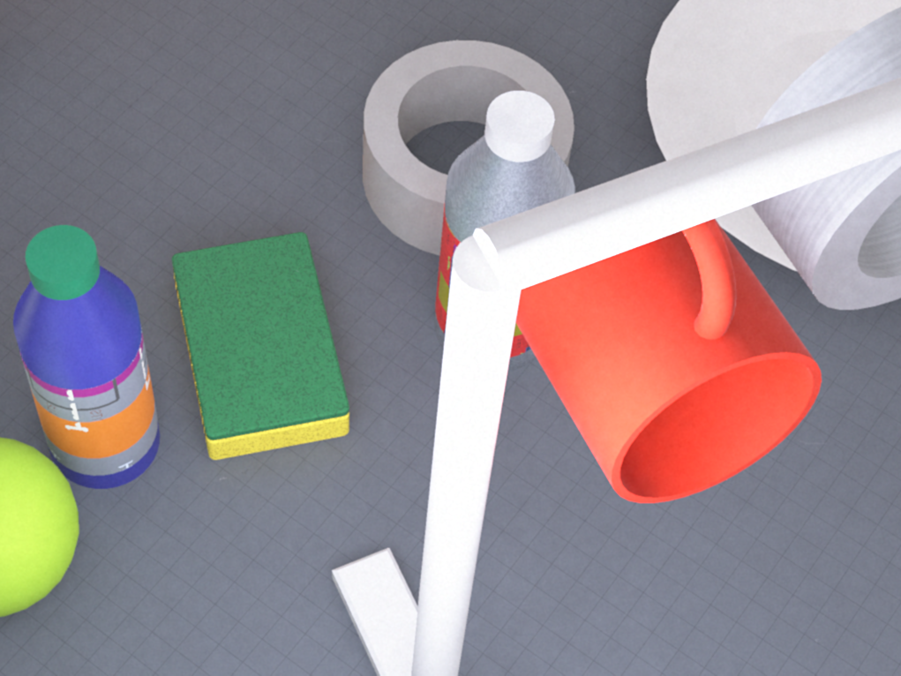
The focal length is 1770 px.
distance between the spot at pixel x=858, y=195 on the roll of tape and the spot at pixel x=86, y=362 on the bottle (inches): 14
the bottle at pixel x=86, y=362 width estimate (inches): 2.1
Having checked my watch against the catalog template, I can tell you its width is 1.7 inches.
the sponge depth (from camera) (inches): 35.2
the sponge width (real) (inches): 2.9
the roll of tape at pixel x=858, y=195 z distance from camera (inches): 22.5
